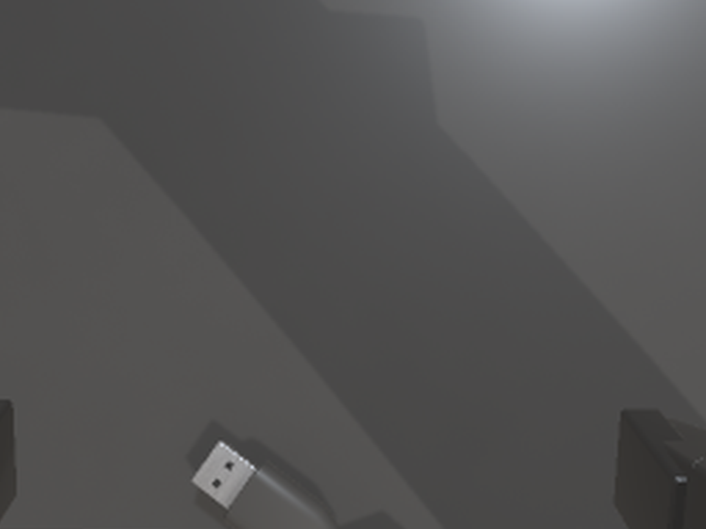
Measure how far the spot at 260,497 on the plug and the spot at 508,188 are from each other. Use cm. 9.8 cm
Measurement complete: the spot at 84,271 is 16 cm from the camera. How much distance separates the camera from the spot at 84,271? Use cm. 16 cm
